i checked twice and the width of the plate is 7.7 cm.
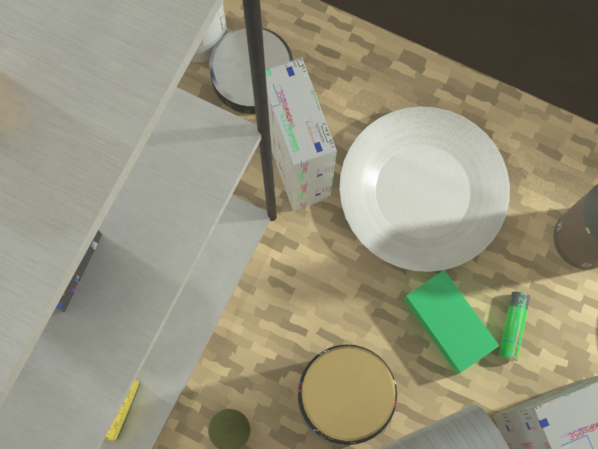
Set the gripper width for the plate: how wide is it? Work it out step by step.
Actual size = 7.7 cm, as given
So the width is 7.7 cm.
